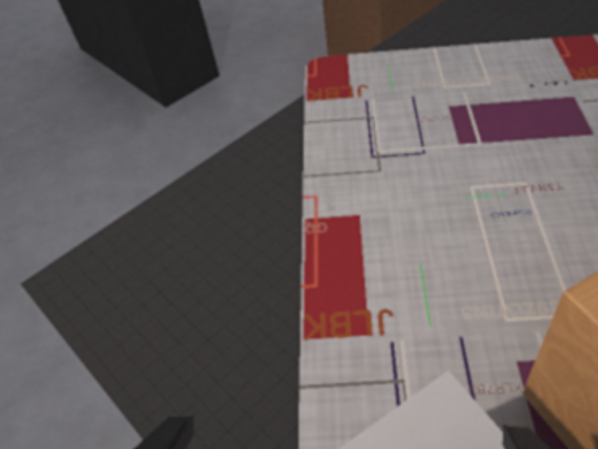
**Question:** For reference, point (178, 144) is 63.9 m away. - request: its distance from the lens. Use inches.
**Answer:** 63.9 m can't be right. It looks like about 63.9 inches.

